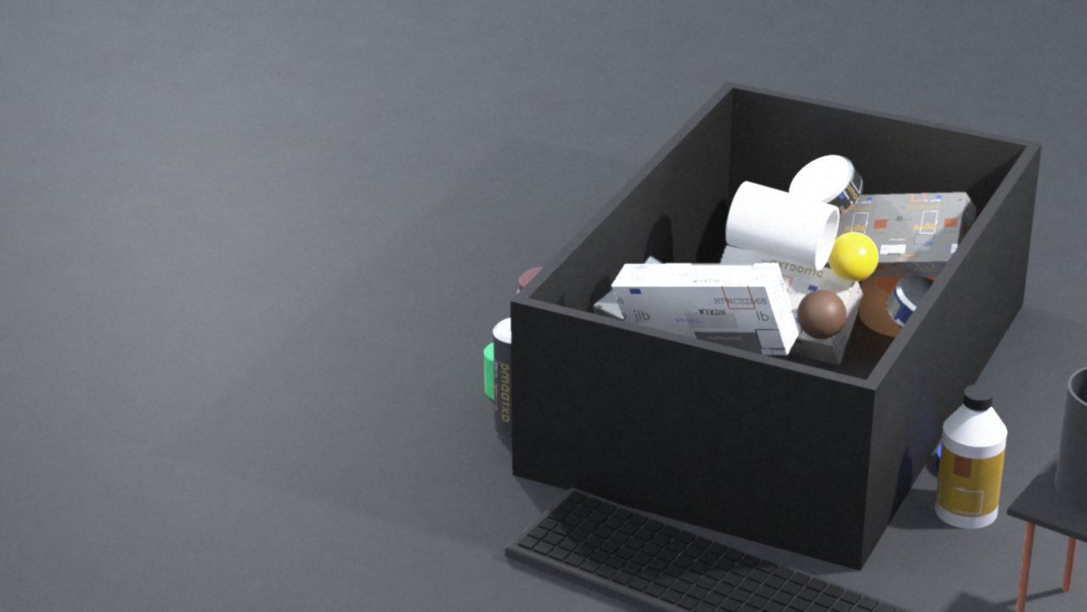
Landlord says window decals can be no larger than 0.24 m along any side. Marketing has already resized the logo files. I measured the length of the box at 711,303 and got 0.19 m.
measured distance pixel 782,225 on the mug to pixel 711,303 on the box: 0.24 m.
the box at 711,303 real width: 0.08 m.
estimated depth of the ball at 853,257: 2.72 m.
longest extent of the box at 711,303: 0.19 m.
